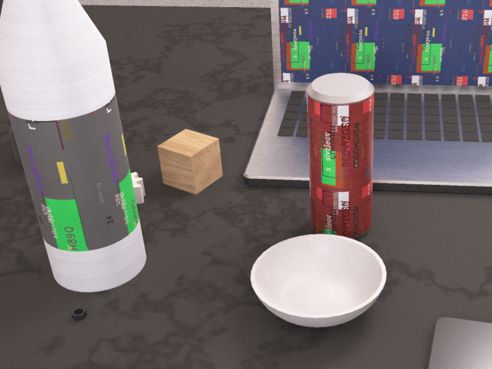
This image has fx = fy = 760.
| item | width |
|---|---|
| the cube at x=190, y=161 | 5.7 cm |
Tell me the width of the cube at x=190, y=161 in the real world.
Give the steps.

Real size ≈ 5.7 cm (your figure)
So the width is 5.7 cm.
